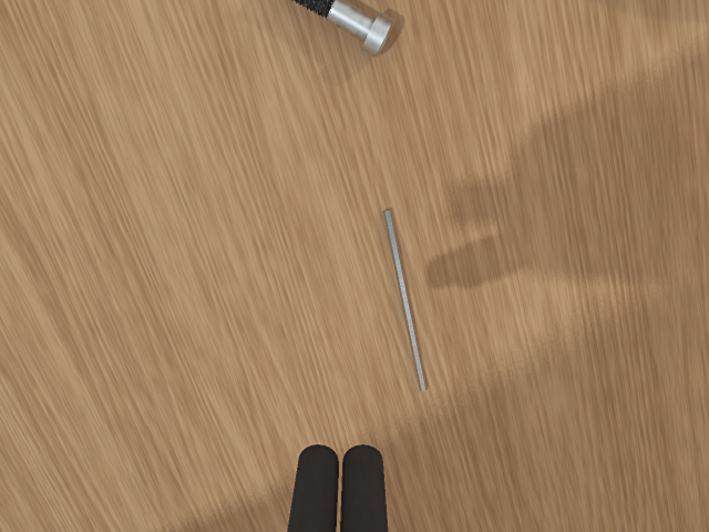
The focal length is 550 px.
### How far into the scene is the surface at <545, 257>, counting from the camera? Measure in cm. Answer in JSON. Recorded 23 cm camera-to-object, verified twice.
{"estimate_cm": 23}

